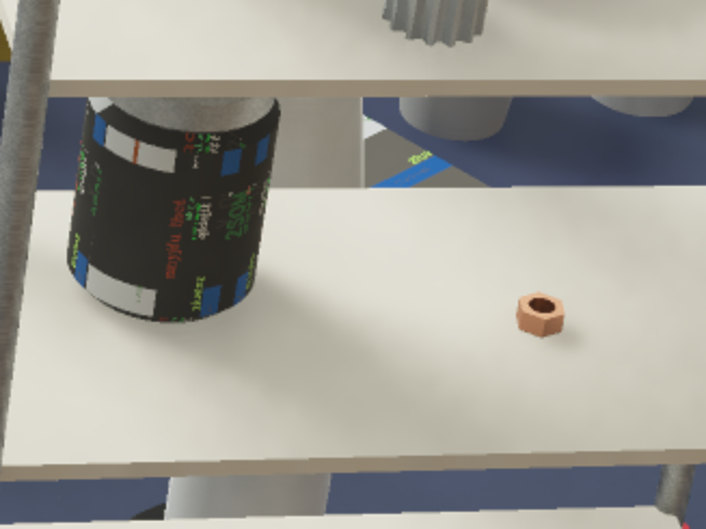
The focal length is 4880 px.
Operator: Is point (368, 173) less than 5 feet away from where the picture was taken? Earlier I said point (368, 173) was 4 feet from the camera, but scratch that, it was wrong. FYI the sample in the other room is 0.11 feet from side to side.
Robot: no
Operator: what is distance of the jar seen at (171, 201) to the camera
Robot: approx. 6 feet
